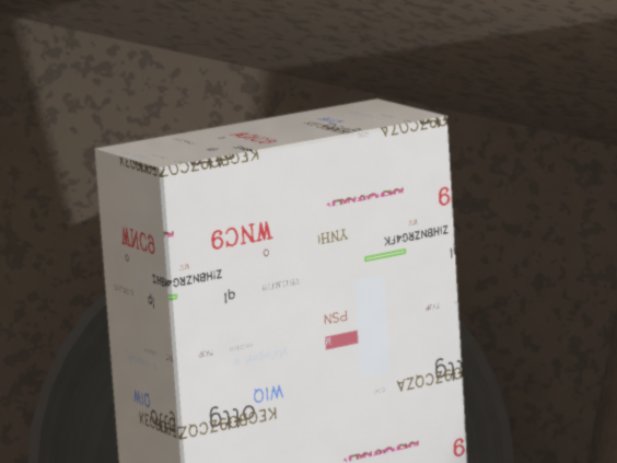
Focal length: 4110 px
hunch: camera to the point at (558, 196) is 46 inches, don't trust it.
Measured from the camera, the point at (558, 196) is 52.9 inches away.
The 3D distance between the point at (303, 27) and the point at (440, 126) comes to 6.4 inches.
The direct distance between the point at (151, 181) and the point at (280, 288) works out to 1.9 inches.
